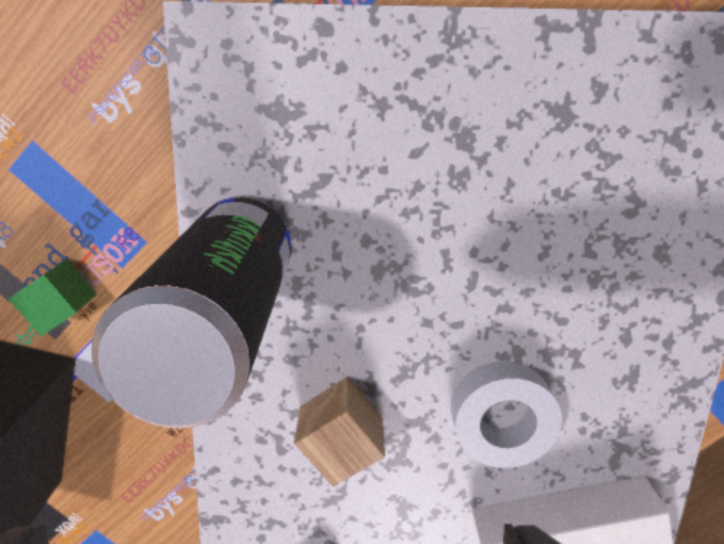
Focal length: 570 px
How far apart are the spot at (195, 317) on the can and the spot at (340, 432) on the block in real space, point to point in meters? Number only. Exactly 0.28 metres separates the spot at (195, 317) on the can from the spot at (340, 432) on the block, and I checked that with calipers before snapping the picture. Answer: 0.28
